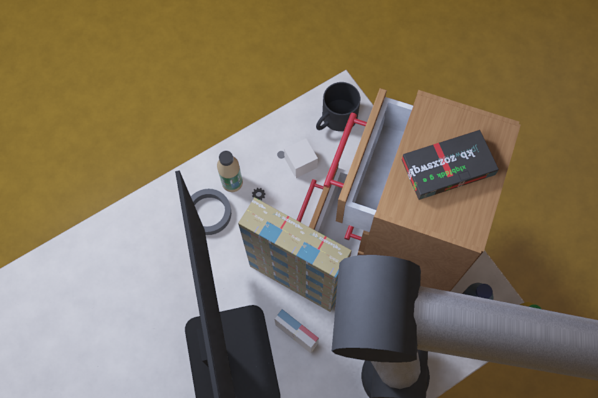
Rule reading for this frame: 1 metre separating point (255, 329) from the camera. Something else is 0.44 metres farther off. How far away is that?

1.44 metres

